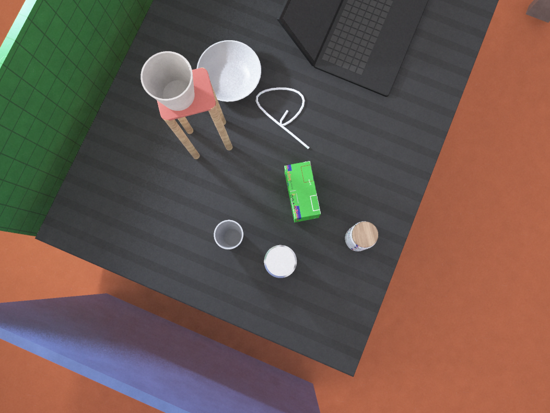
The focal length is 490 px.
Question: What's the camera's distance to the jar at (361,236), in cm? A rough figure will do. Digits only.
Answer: 108

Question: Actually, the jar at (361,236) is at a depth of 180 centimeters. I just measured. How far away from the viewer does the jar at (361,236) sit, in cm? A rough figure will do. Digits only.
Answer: 180

